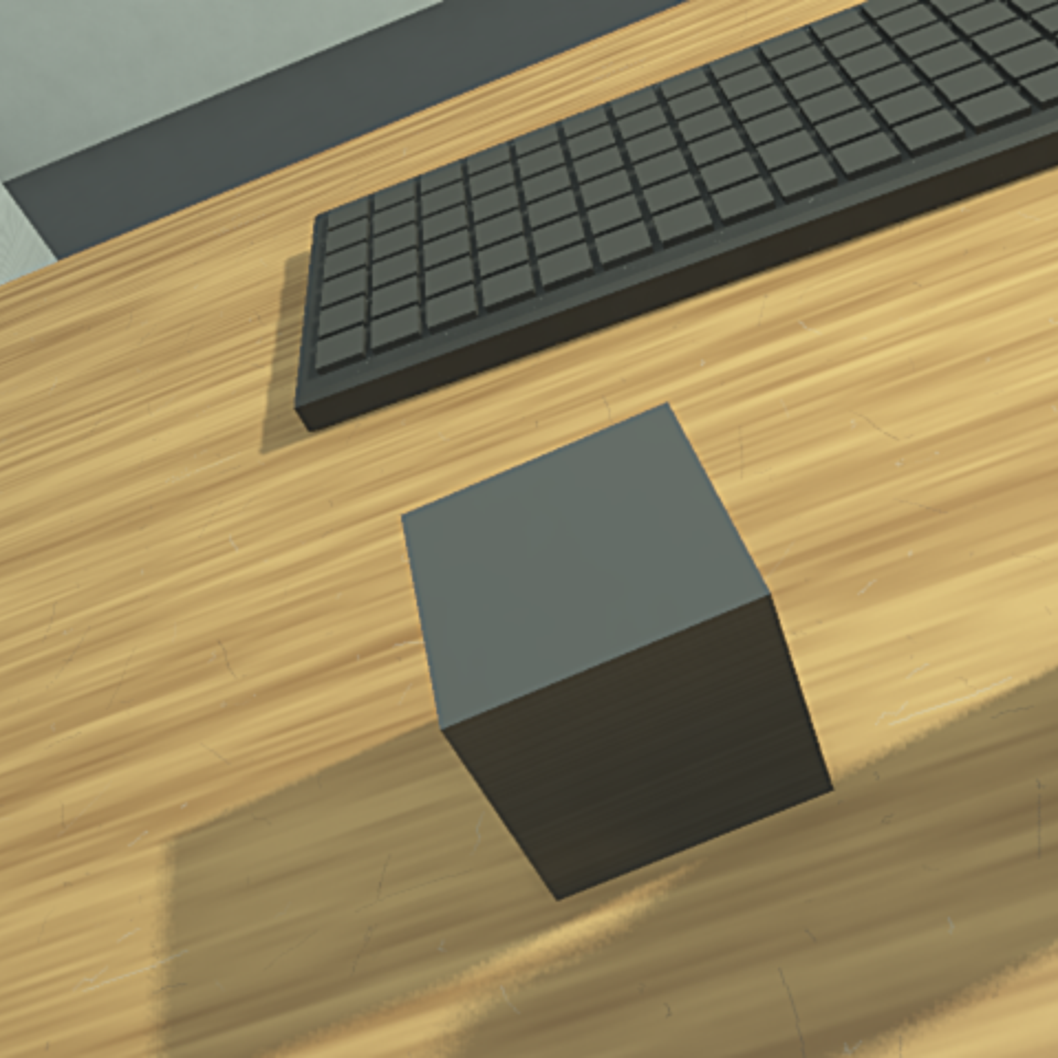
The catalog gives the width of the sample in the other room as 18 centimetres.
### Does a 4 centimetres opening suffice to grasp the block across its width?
nope

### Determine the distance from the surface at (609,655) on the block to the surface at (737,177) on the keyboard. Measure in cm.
22

